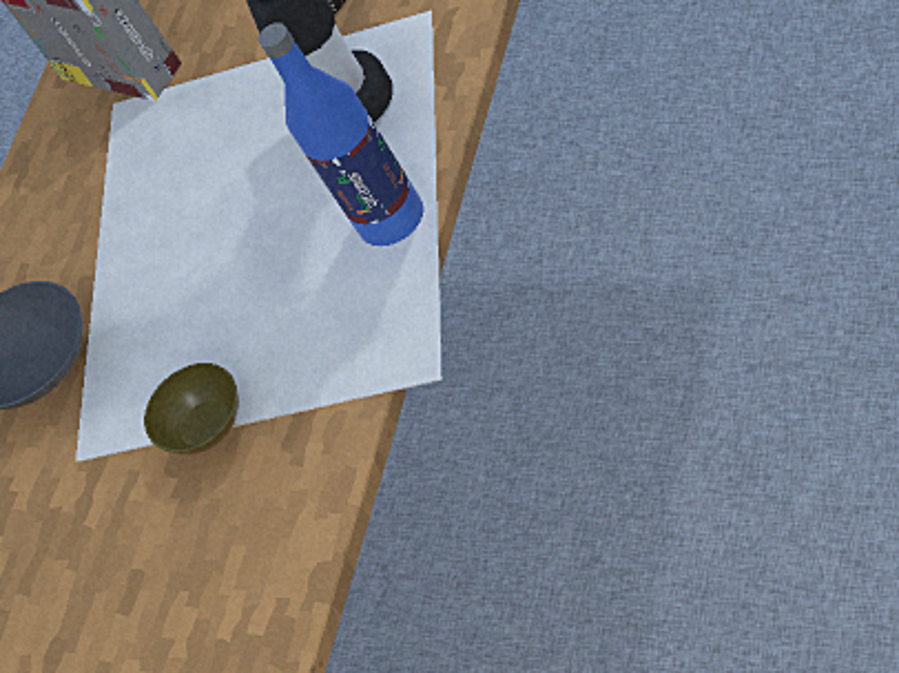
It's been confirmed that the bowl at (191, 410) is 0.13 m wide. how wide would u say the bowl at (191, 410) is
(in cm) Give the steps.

Real span = 13.0 cm (your figure)
Answer: 13.0 cm
